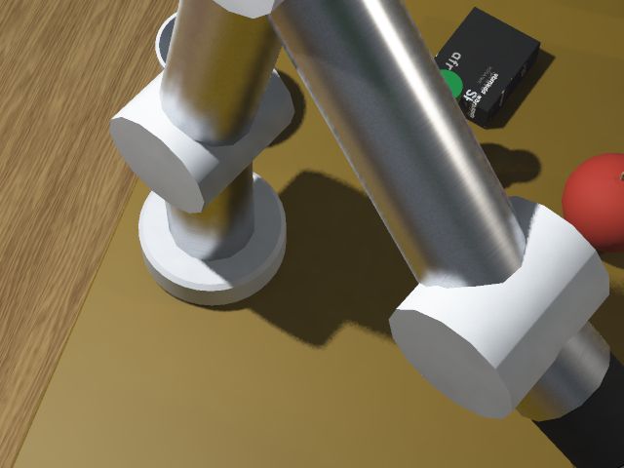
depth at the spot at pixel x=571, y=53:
140 cm
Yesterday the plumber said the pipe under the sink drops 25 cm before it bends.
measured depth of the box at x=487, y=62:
136 cm
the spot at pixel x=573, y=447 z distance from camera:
97 cm
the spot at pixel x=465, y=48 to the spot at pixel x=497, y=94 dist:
6 cm
